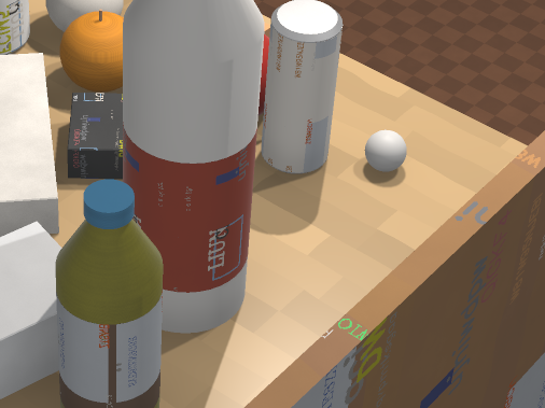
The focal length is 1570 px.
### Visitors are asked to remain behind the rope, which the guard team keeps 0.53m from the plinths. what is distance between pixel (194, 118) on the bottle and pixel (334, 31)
0.217m

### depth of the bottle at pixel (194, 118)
0.965m

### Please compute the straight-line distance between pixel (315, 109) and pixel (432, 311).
0.234m

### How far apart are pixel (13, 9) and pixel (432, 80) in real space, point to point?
1.568m

